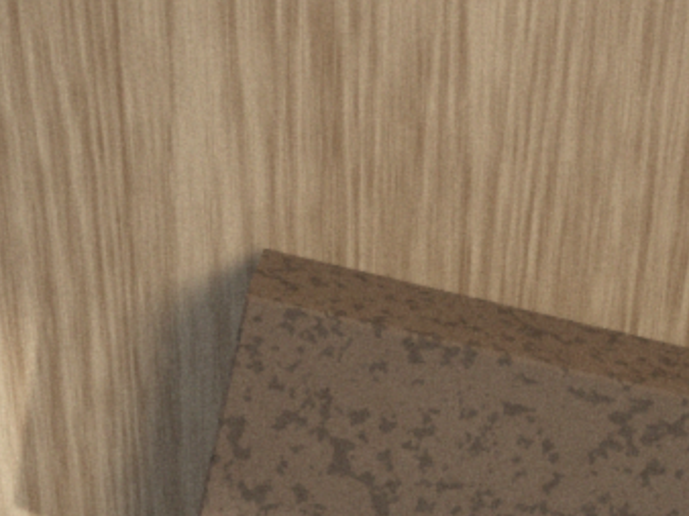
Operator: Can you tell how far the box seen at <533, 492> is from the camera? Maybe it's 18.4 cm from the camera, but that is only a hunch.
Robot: 16.4 cm
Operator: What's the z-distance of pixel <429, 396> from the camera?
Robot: 15.8 cm
